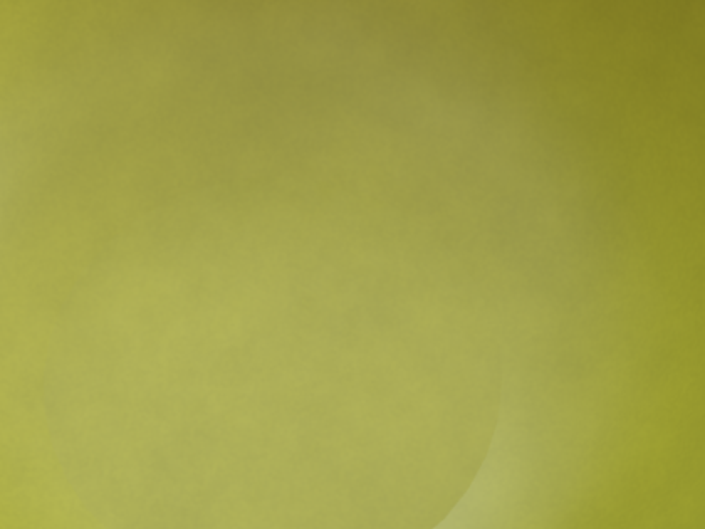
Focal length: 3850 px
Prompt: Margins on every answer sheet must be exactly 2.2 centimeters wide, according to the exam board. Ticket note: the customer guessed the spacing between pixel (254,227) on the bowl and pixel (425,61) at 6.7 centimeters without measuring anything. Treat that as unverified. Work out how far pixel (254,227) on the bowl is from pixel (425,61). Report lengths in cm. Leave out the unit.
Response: 3.6

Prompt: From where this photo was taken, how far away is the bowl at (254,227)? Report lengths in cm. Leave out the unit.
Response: 57.1

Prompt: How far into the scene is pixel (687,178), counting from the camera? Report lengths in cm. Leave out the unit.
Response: 55.1

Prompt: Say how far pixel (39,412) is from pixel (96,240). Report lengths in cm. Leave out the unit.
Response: 2.9

